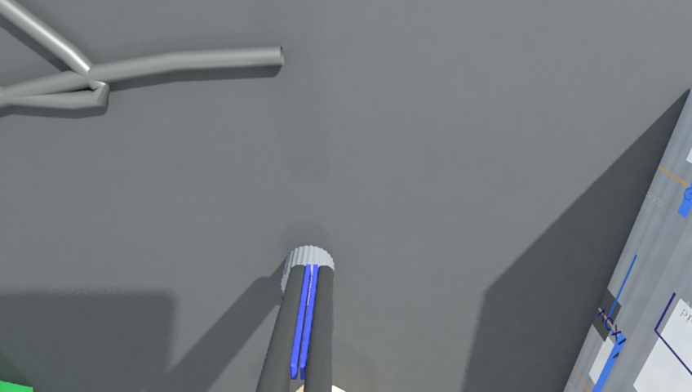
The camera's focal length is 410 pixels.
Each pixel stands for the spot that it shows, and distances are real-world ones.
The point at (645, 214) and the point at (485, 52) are 8.5 cm apart.
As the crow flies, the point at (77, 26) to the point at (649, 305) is 20.8 cm.
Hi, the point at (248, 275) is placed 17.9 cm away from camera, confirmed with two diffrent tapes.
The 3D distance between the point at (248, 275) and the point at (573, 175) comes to 13.7 cm.
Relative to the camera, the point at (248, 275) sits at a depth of 17.9 cm.
